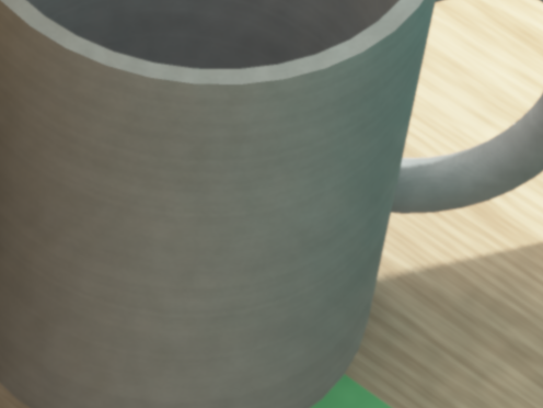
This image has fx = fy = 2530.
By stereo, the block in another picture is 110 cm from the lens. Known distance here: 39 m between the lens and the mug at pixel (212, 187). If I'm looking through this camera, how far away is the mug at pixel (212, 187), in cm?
Roughly 38.7 cm. The 39 m figure must have the wrong number or unit.
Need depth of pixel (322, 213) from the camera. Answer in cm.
40.2 cm
